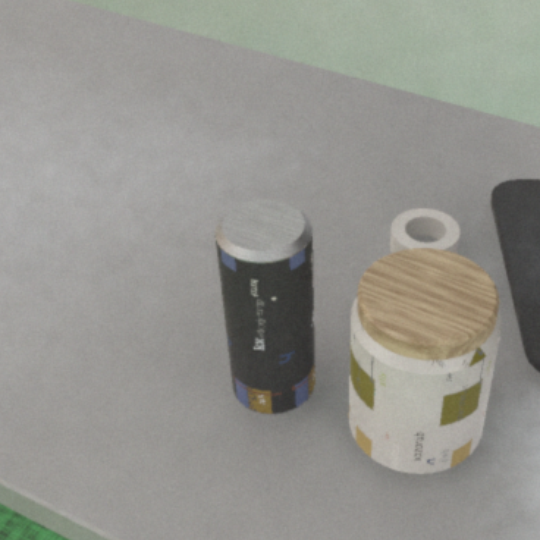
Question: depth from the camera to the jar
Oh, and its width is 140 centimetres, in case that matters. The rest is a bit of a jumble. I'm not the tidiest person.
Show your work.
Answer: 140 centimetres can't be right, so I'll go by the picture.
True size ≈ 7.9 cm
Opposite edges: (349, 358), (493, 363)
Size in the image = √((493 − 349)² + (363 − 358)²) = 144 px
Focal length ≈ 850 px
Depth = focal length × true size ÷ size in the image = 850 × 7.9 ÷ 144 = 46.6 cm
